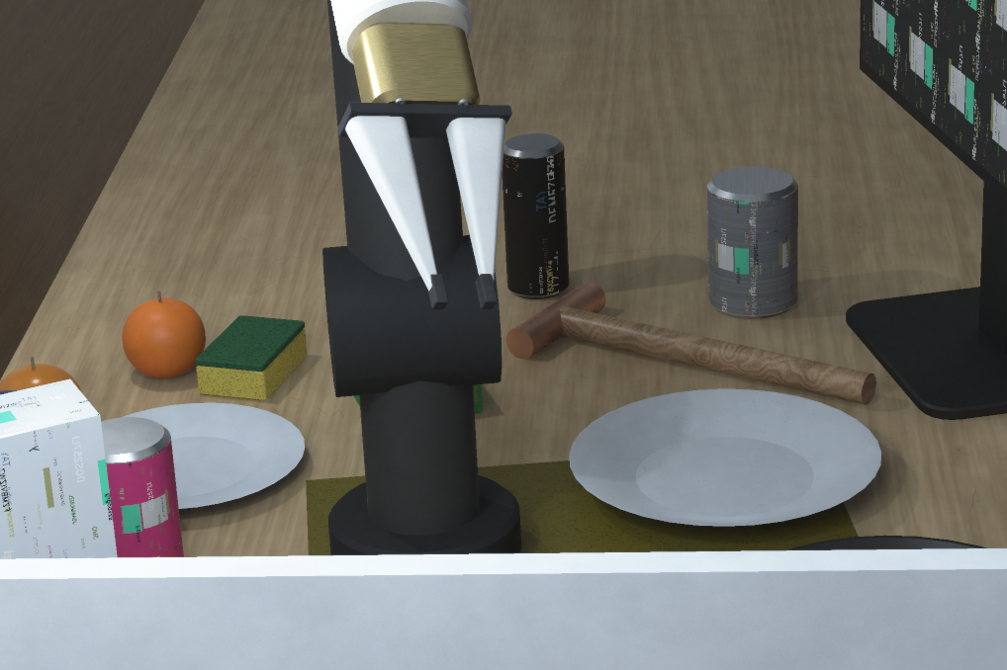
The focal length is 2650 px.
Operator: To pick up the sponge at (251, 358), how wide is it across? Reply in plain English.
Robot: The sponge at (251, 358) measures 0.08 m across.
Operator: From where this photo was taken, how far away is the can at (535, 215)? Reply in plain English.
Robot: The z-distance from the camera to the can at (535, 215) is 2.22 m.
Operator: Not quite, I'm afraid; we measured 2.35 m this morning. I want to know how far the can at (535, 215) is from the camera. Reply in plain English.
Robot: Measured from the camera, the can at (535, 215) is 2.35 m away.
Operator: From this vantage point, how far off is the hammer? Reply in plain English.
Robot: Relative to the camera, the hammer sits at a depth of 2.22 m.
